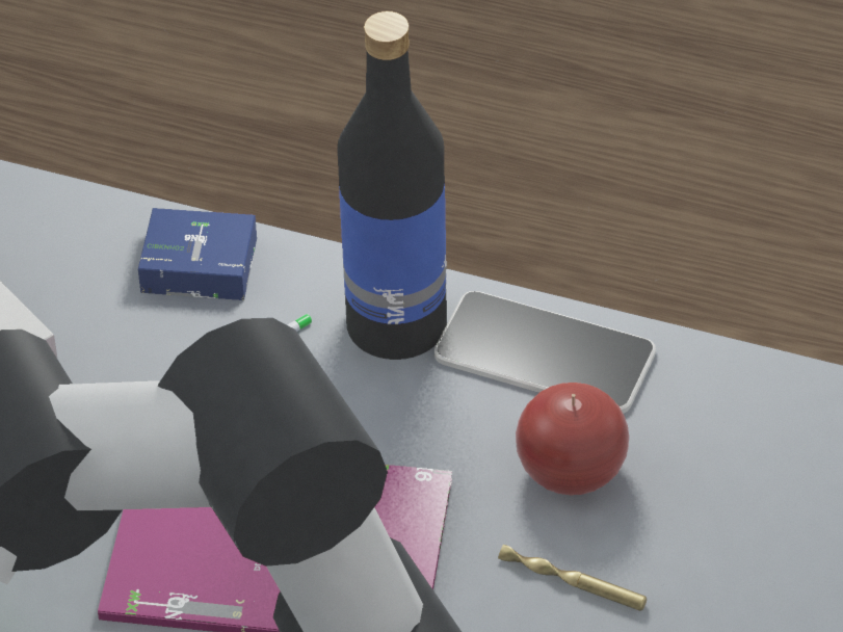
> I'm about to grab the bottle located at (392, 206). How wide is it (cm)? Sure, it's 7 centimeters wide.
7 centimeters.
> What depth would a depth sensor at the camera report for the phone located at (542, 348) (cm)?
Approximately 223 centimeters.
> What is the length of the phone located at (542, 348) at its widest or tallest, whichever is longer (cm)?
Approximately 14 centimeters.
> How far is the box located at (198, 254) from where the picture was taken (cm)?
Approximately 228 centimeters.
